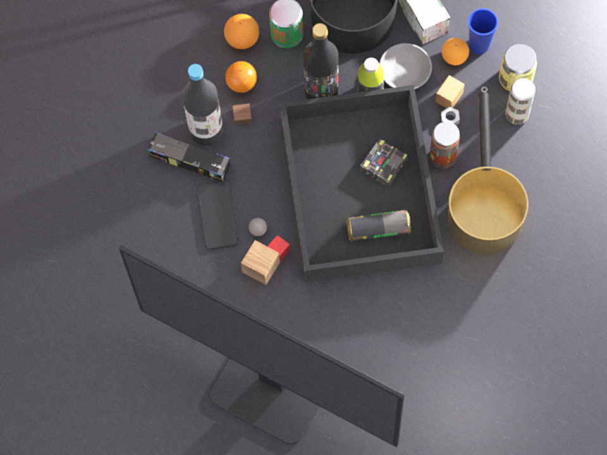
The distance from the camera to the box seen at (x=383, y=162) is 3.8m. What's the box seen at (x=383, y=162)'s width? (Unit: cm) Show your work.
Depth ≈ 380.0 cm (as stated)
Edges: (369, 153), (397, 172)
Size in pixels = sqrt((397 - 369)^2 + (172 - 153)^2) = 34 px
Focal length ≈ 1700 px
Real size = depth * size in pixels / focal length = 380.0 * 34 / 1700 = 7.6 cm
